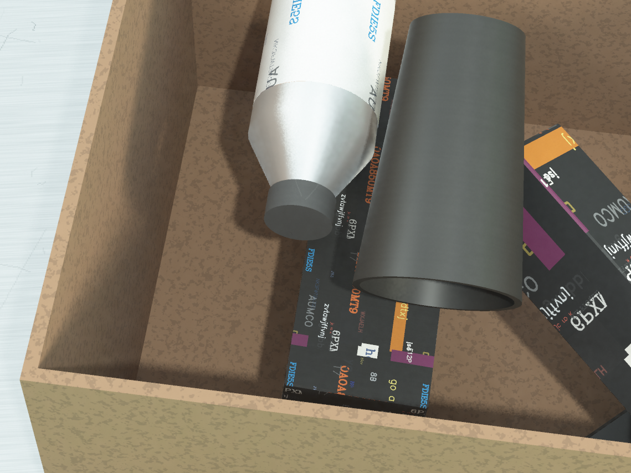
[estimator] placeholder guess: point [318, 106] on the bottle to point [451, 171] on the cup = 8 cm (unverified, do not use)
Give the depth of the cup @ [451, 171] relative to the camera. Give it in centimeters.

75.5

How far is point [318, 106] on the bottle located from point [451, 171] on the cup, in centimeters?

9.7

